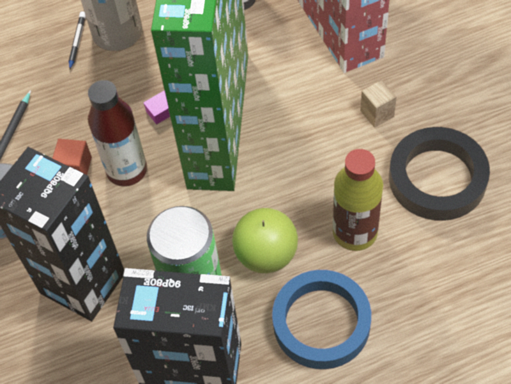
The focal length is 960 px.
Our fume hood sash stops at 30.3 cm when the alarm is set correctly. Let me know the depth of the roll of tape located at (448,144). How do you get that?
Actual size ≈ 11.1 cm
Opposite edges: (389, 173), (489, 173)
Size in pixels = 489 - 389 = 100 px
Distance from the camera = focal length · actual size / size in pixels = 960 · 11.1 / 100 = 106.6 cm
